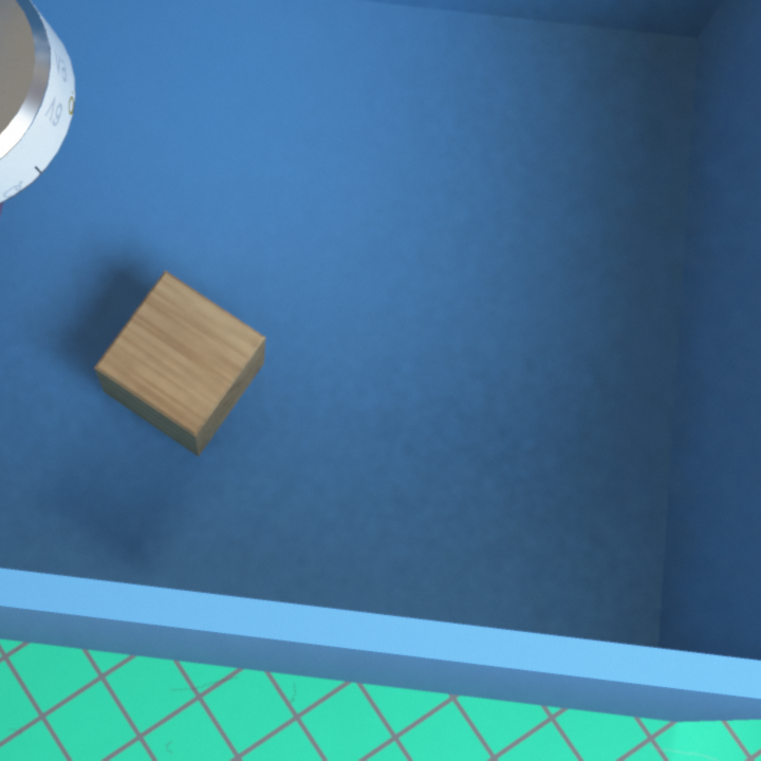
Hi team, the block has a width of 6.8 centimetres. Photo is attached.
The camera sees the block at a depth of 79 centimetres.
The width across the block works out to 6.8 centimetres.
